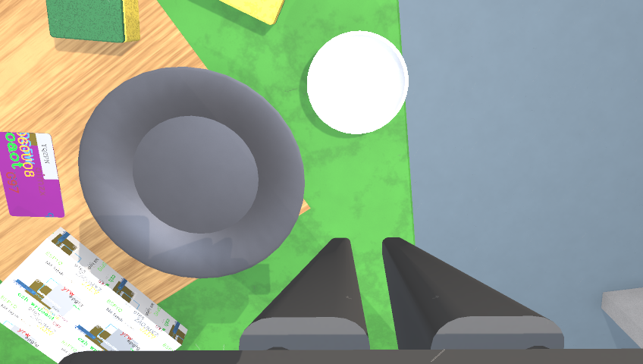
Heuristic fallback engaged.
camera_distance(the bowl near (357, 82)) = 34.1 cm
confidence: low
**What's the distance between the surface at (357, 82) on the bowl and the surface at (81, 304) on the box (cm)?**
35.2 centimeters

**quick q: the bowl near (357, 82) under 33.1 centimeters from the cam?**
no

